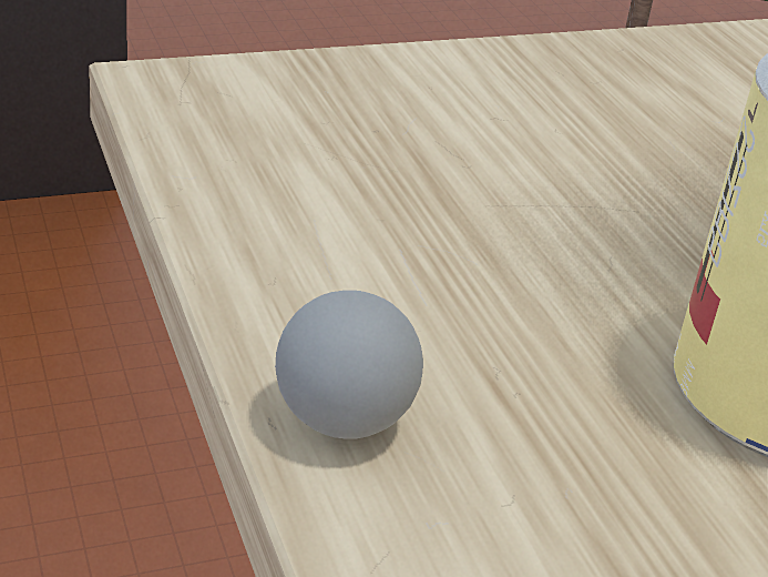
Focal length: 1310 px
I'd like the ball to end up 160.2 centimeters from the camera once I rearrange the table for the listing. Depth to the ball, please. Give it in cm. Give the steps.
Physical size ~ 4.1 cm
Endpoints: (297, 311), (400, 415)
Size in the image = sqrt((400 - 297)**2 + (415 - 311)**2) = 146 px
Depth = focal length * physical size / size in the image = 1310 * 4.1 / 146 = 36.8 cm
